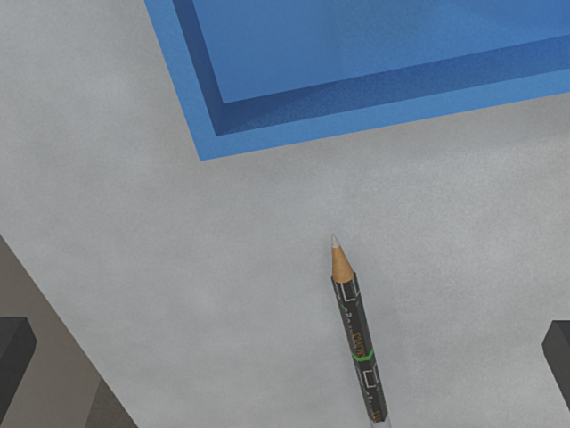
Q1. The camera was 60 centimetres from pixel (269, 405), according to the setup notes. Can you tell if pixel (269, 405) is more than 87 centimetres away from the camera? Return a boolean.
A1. false

